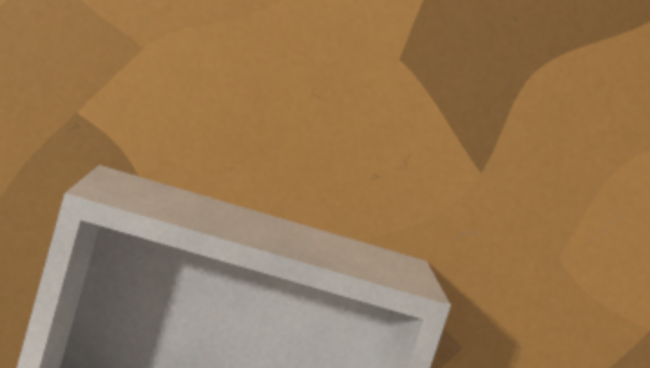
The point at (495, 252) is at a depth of 0.241 m.
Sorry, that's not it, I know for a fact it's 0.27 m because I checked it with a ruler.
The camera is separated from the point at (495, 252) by 0.27 m.
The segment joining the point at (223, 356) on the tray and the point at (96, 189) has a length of 0.07 m.
